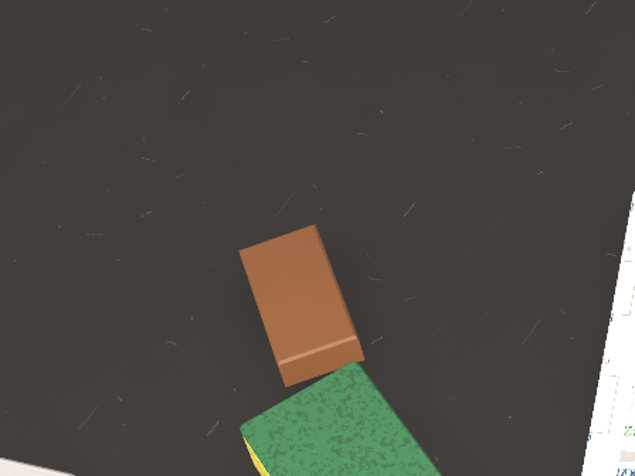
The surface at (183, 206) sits 1.3 metres from the camera.
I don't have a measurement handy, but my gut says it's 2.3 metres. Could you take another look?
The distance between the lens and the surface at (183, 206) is 1.3 metres.
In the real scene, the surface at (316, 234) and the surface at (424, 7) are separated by 0.2 metres, point to point.
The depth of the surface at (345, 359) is 1.2 metres.
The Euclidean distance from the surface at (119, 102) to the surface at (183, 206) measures 0.1 metres.
